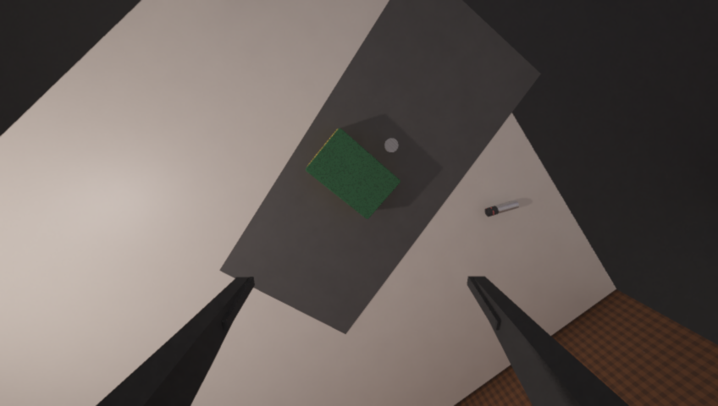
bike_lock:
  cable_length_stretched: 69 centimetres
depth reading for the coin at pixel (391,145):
41 centimetres
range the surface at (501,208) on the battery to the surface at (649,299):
160 centimetres
